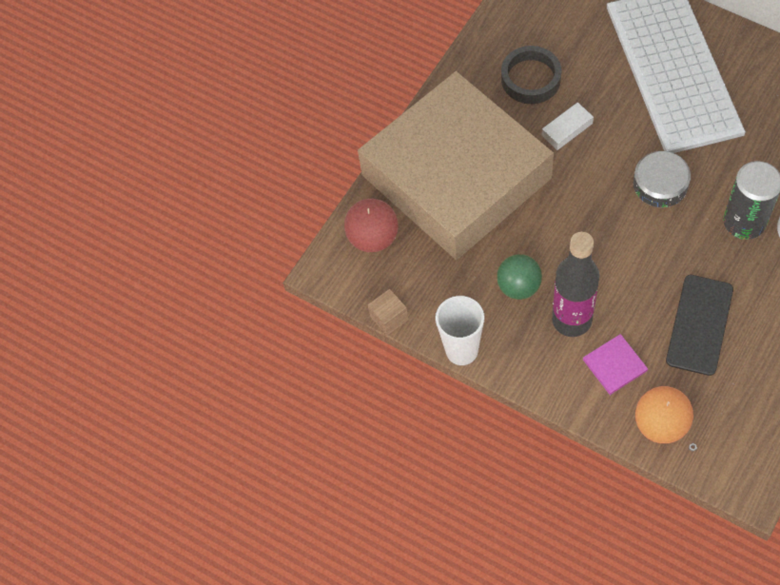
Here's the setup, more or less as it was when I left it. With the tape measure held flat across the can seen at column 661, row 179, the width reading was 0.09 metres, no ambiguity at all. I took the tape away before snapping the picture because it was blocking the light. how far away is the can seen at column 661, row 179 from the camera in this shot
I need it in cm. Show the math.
Real size ≈ 9.0 cm (given)
Edge pixels: (633, 179), (690, 179)
Apparent size = 690 − 633 = 57 px
Focal length ≈ 1220 px
Depth = focal length × real size / apparent size = 1220 × 9.0 / 57 = 192.6 cm
